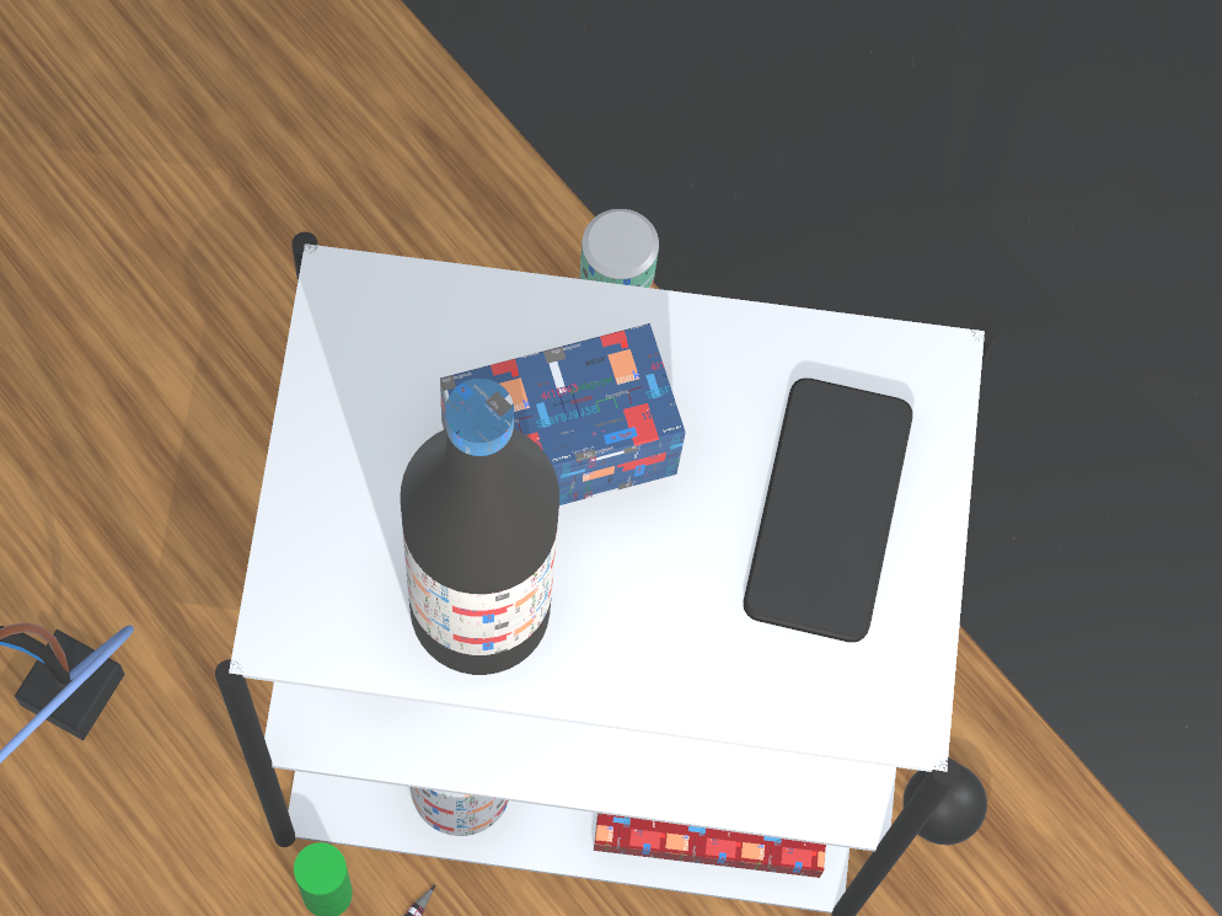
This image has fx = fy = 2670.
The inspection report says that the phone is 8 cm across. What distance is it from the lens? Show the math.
Real size = 8.0 cm (your figure)
Edge pixels: (766, 496), (891, 523)
Apparent size = sqrt((891 - 766)^2 + (523 - 496)^2) = 128 px
Depth = focal length * real size / apparent size = 2670 * 8.0 / 128 = 166.9 cm
